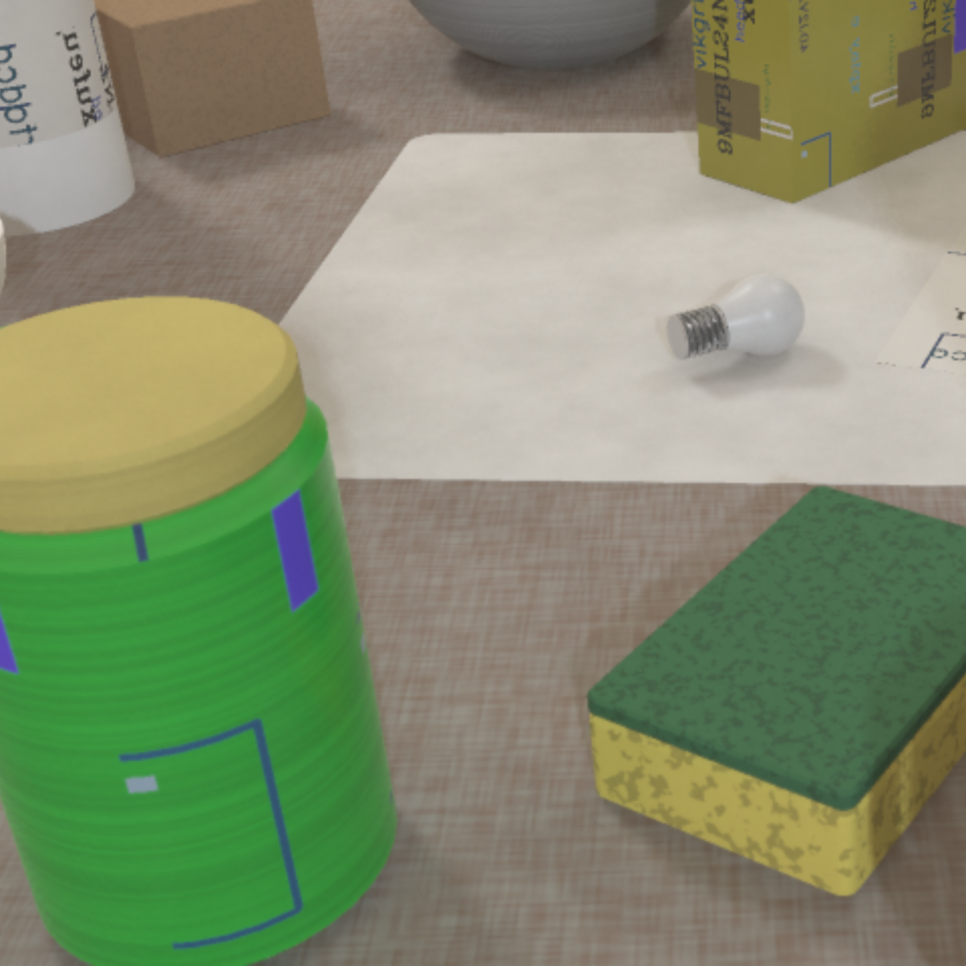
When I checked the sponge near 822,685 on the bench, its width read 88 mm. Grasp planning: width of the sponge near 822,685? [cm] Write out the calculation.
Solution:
Real size ~ 8.8 cm, as given
No estimate is needed, so the answer is 8.8 cm.
